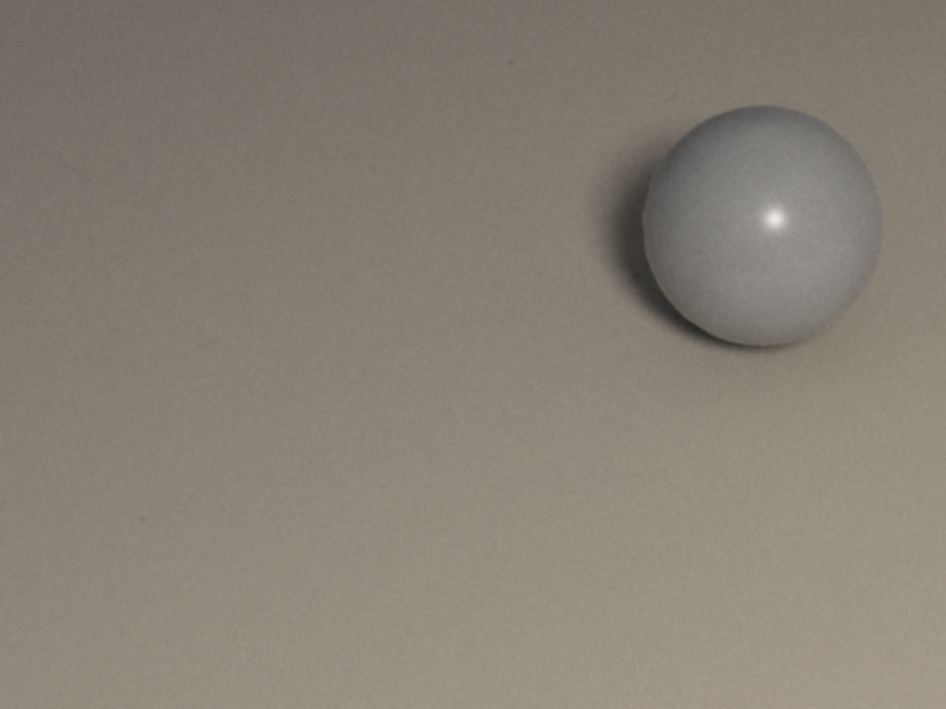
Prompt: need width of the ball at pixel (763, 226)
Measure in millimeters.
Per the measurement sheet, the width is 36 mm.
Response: 36 mm, going by the figure you gave.

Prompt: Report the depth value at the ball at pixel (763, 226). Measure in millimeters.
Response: That's 480 mm.

